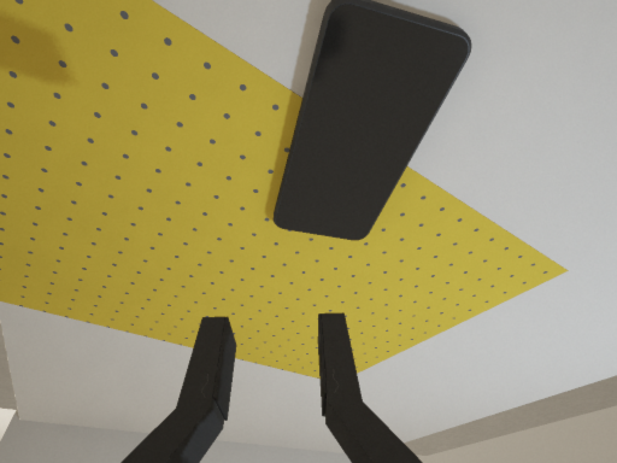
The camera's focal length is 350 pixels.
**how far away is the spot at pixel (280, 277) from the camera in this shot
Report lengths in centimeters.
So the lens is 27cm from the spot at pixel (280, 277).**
It's 27cm away.

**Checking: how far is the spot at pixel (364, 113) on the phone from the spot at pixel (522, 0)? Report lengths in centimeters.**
It comes to 7cm.

